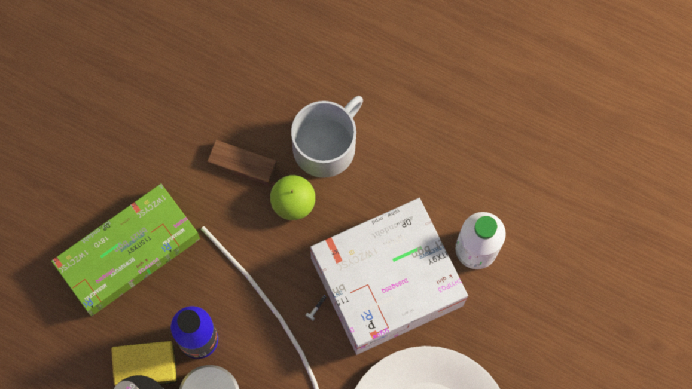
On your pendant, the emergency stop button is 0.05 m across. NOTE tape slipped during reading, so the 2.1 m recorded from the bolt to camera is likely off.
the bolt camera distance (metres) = 2.07
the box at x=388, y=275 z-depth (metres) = 2.01
